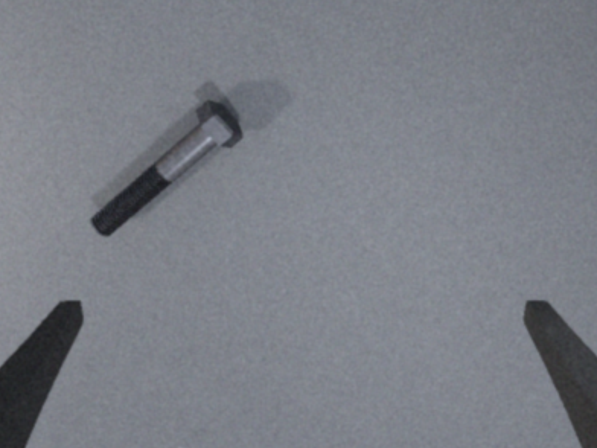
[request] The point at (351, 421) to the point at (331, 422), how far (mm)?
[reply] 7 mm
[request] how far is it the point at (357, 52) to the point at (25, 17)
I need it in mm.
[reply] 90 mm
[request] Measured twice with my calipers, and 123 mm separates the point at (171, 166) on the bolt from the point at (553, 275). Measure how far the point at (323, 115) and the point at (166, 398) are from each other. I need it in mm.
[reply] 116 mm
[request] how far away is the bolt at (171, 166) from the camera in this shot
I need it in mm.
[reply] 178 mm
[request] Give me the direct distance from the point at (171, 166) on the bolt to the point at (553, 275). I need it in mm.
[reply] 123 mm
